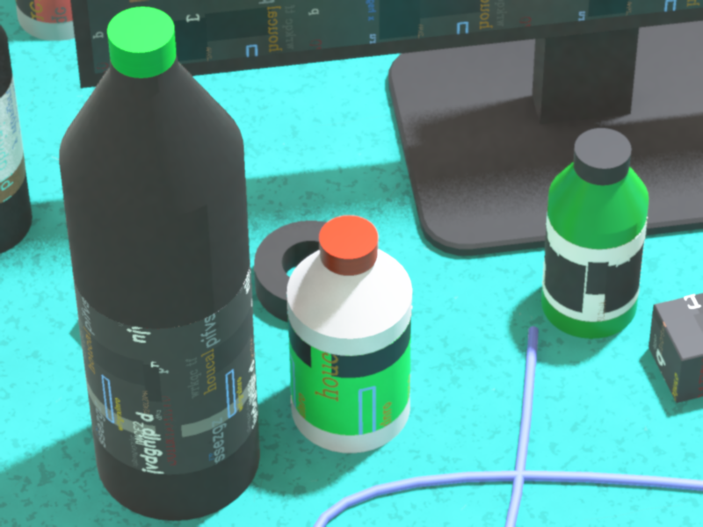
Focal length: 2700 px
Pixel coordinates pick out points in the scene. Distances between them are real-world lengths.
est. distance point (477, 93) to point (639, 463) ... 0.9 feet
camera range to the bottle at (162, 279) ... 4.2 feet
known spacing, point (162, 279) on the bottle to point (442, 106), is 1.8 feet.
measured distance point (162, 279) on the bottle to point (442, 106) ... 1.8 feet
